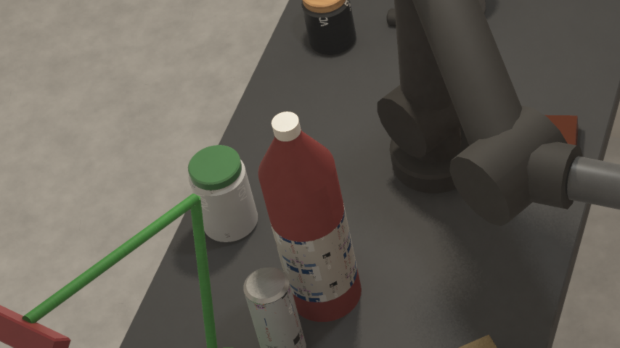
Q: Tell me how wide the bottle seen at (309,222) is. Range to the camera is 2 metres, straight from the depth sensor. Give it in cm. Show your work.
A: Depth = 200.0 cm (as stated)
Edges: (270, 224), (344, 208)
Span in pixels = sqrt((344 - 270)^2 + (224 - 208)^2) = 76 px
Focal length: about 1650 px
Real span = depth * span in pixels / focal length = 200.0 * 76 / 1650 = 9.2 cm
